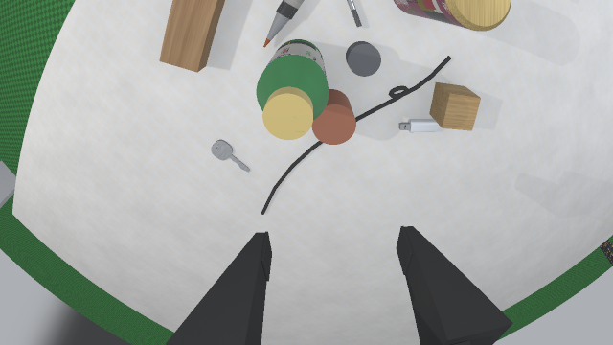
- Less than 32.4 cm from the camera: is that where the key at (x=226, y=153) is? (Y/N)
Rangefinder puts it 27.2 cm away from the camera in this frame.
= Y
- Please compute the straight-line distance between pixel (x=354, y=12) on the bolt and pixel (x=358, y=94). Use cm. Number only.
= 7.1
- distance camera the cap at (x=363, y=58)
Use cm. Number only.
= 20.7
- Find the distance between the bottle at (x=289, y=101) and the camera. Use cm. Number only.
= 12.6
